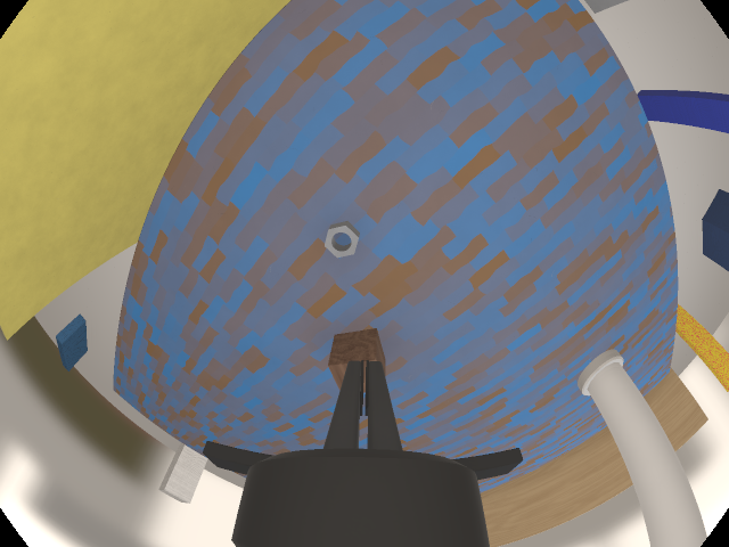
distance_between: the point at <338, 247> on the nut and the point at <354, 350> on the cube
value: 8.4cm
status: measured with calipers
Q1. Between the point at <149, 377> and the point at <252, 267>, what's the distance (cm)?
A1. Straight line: 32.2cm.

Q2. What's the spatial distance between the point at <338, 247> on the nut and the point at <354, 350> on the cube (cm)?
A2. It comes to 8.4cm.

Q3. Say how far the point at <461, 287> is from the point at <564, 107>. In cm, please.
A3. 17.1cm

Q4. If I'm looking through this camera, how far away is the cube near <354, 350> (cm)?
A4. Depth: 21.3cm.

